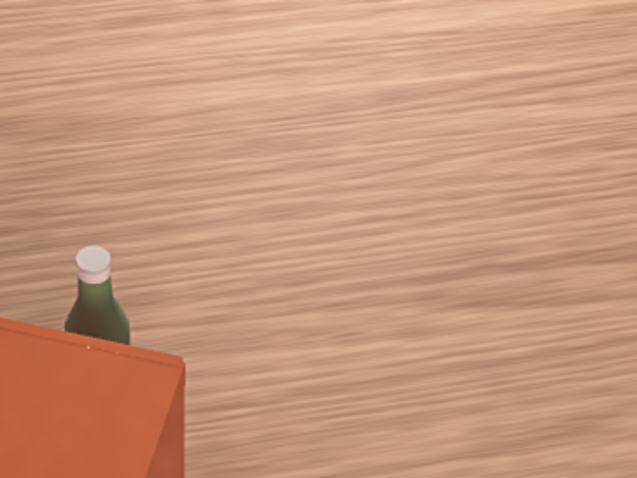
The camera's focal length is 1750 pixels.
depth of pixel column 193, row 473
approx. 5.4 ft
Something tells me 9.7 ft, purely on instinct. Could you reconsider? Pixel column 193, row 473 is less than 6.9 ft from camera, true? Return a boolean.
true
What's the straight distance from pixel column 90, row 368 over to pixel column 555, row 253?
approx. 2 ft
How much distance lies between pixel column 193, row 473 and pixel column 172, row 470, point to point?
approx. 0.5 ft
